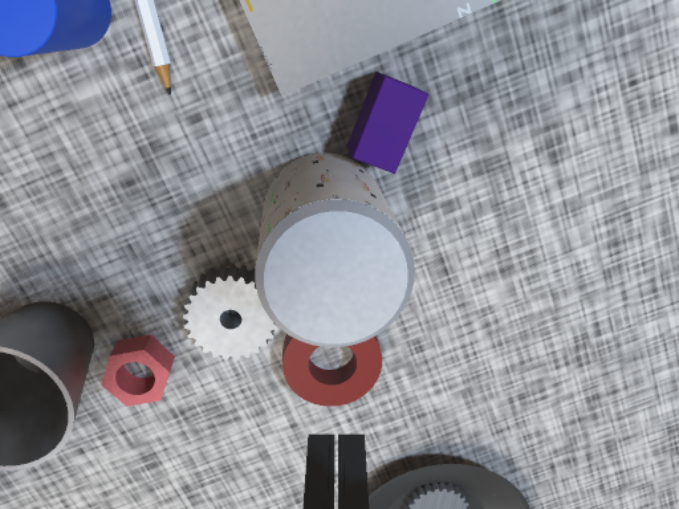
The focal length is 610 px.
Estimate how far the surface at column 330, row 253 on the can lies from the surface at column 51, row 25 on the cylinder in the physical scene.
I get 152 mm.
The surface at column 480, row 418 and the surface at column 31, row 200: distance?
Somewhere around 336 mm.
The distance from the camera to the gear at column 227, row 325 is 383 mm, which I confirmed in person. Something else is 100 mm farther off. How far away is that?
Going by the figure you gave, it's 483 mm.
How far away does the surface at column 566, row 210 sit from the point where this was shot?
It's 391 mm away.
